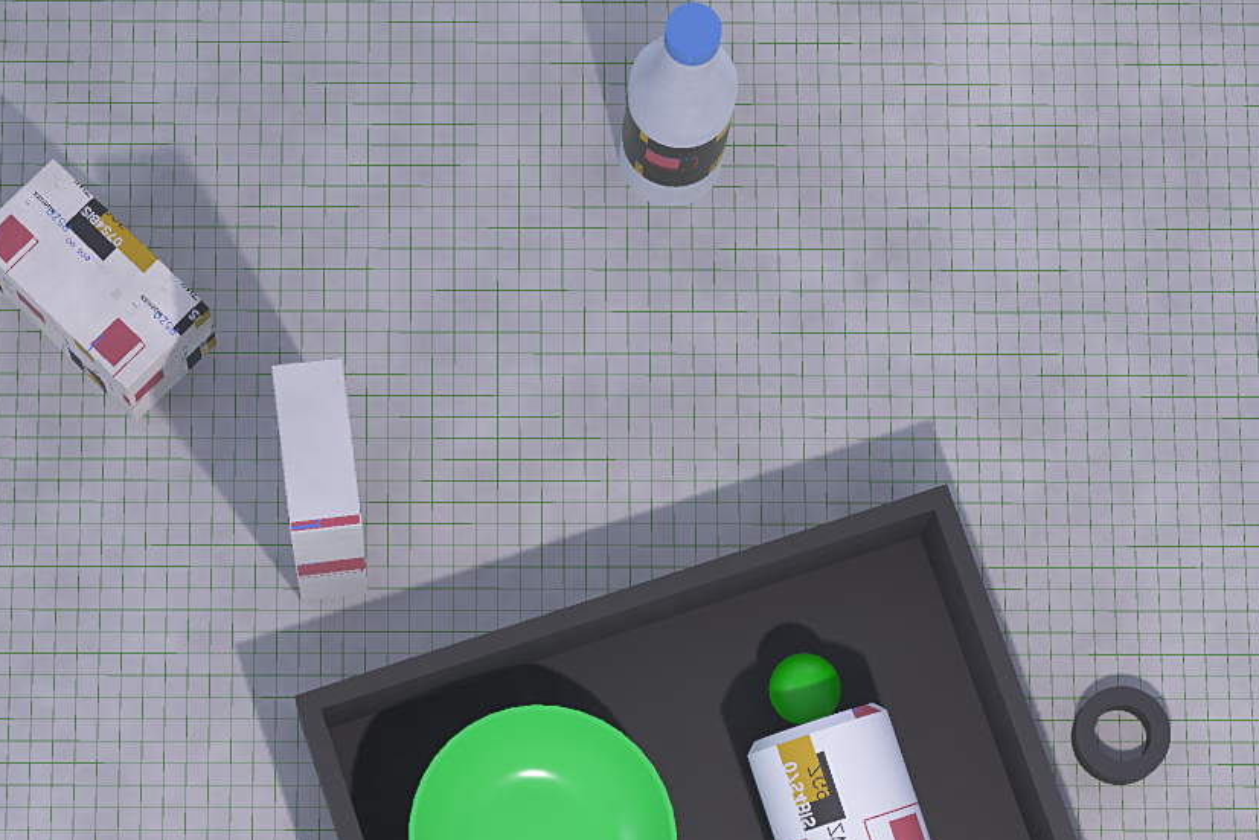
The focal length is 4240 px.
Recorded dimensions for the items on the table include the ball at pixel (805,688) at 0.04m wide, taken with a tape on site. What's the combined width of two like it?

0.08m

